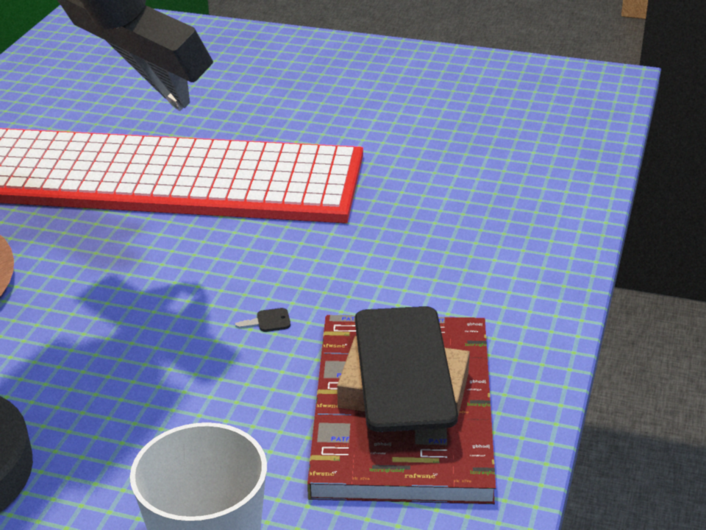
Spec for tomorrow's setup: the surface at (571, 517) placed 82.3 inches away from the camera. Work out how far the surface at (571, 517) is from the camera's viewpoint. About 68.5 inches from the camera.
